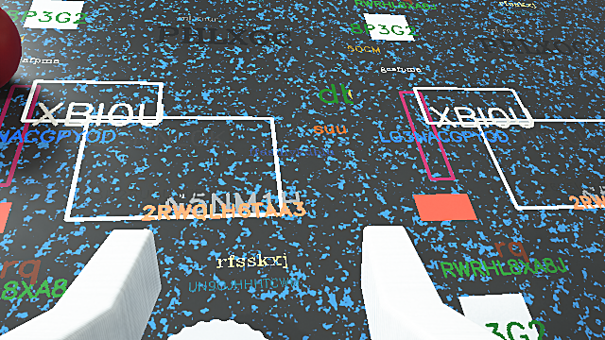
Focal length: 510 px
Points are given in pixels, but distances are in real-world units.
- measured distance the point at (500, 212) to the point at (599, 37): 232 millimeters
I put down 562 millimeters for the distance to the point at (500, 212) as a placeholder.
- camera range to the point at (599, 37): 419 millimeters
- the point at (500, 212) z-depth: 284 millimeters
